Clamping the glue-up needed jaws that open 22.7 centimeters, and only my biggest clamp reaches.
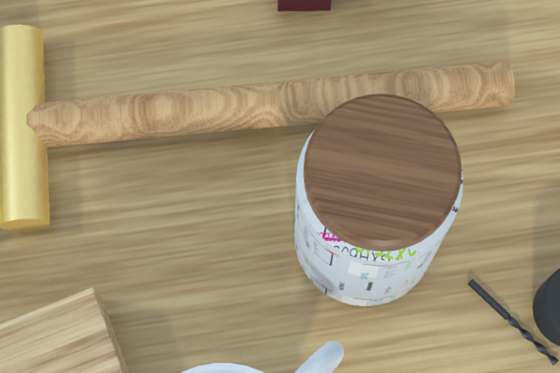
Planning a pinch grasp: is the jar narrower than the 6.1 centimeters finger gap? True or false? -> false
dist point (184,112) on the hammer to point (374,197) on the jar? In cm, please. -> 17
